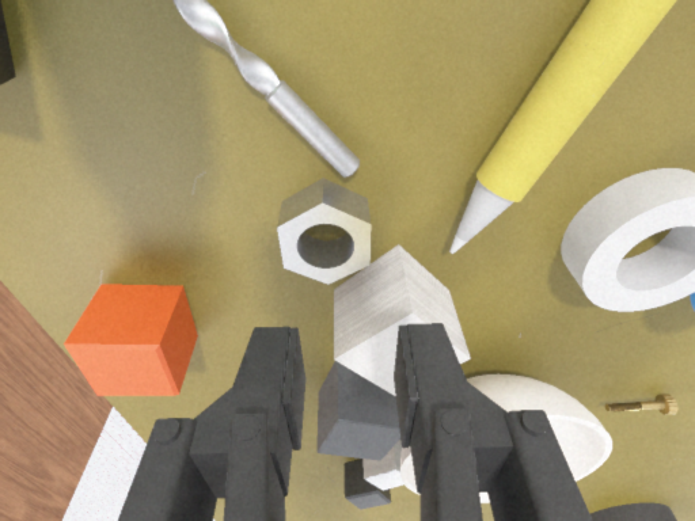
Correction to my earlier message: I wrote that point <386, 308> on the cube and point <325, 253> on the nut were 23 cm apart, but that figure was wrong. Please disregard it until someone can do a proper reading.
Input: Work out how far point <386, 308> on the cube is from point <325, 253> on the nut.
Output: 3.2 cm
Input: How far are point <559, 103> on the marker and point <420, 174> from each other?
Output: 4.8 cm
